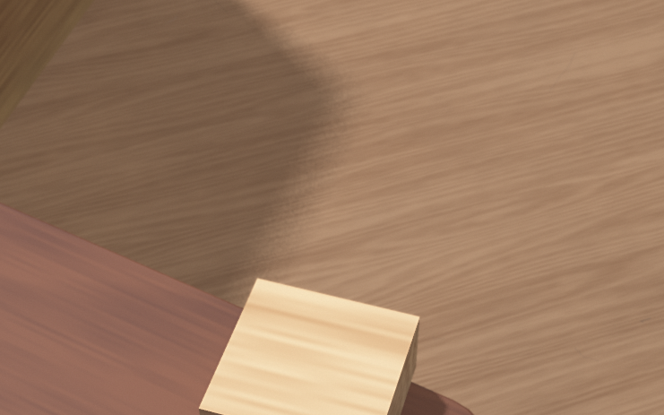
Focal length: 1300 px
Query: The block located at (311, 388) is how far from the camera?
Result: Roughly 286 millimeters.
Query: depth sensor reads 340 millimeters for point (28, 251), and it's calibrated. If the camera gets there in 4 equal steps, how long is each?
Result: 85 millimeters.
